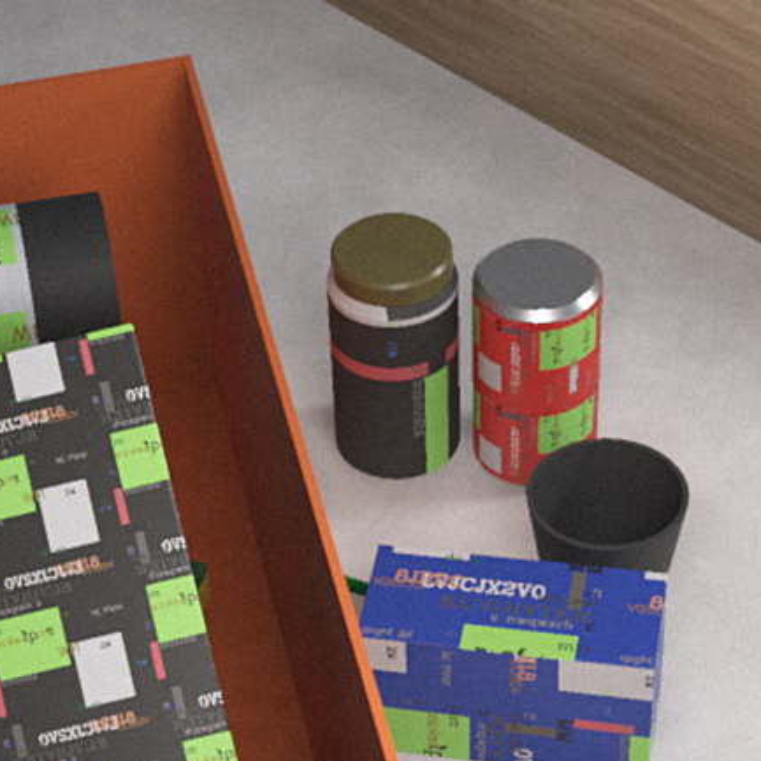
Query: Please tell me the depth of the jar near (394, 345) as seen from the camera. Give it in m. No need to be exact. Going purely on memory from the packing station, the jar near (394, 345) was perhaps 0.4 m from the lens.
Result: 1.4 m.
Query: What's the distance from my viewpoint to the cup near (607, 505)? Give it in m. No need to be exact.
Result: 1.4 m.
